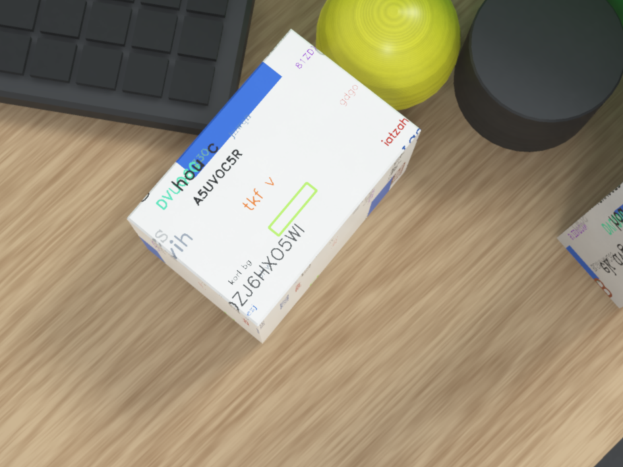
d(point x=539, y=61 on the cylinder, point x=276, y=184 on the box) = 11 cm.
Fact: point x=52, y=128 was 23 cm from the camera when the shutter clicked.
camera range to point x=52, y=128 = 23 cm.
